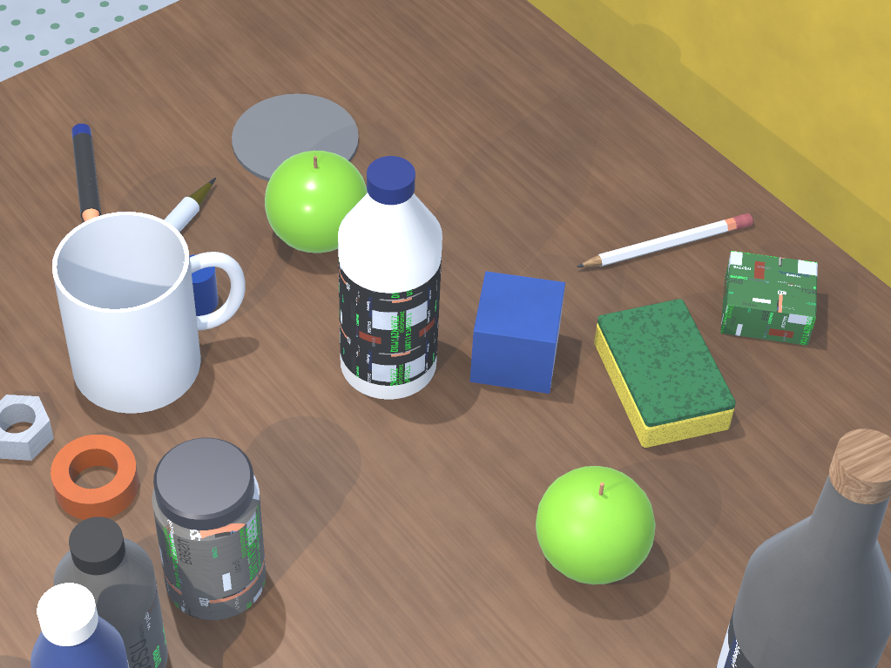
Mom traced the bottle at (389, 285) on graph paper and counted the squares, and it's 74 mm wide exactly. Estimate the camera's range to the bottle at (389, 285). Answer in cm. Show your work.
Actual size = 7.4 cm (as stated)
Edge pixels: (339, 277), (440, 277)
Apparent size = 440 − 339 = 101 px
Focal length ≈ 1760 px
Depth = focal length × actual size / apparent size = 1760 × 7.4 / 101 = 129.0 cm
